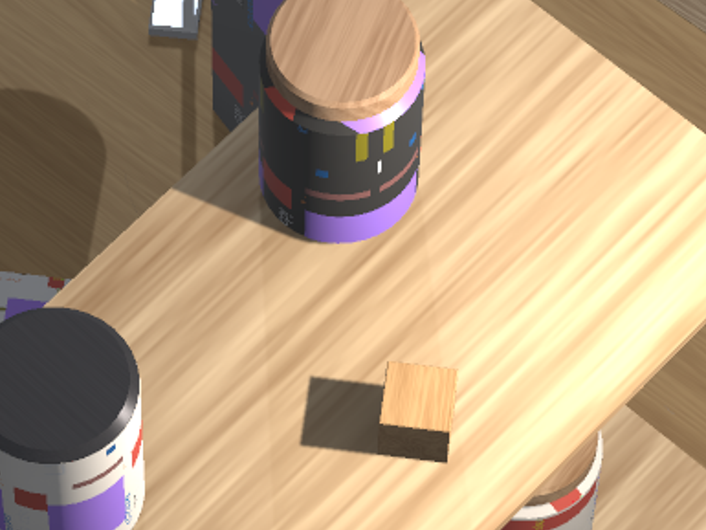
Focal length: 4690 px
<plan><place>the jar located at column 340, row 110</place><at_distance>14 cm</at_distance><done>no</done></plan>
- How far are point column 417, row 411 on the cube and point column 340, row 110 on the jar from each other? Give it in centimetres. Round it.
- approximately 14 cm
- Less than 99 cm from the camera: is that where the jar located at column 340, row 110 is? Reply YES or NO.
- NO
